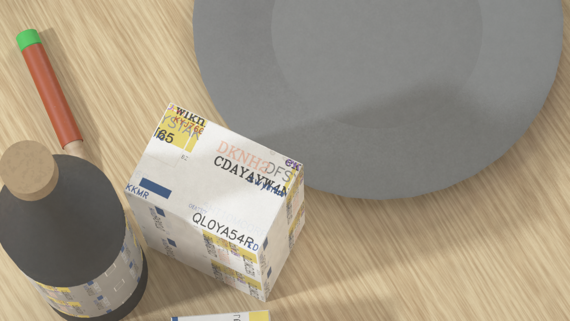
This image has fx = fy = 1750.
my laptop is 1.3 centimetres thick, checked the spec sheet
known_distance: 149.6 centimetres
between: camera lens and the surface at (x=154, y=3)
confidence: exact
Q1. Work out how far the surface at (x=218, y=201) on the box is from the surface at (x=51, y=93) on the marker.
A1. 26.4 centimetres

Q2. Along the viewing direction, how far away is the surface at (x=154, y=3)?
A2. 149.6 centimetres

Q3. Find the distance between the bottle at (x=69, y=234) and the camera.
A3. 118.5 centimetres

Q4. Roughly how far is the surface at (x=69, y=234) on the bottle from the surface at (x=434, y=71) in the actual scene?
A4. 41.3 centimetres

